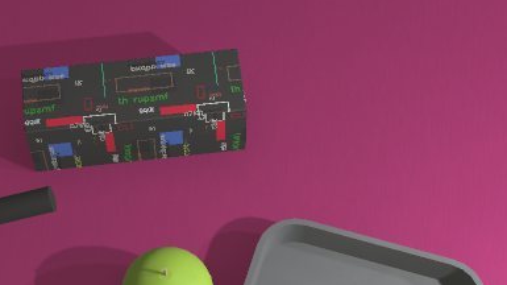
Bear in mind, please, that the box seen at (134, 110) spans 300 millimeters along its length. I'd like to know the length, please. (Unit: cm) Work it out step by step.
True size: about 30.0 cm (your figure)
There's nothing to calculate: the length is 30.0 cm.
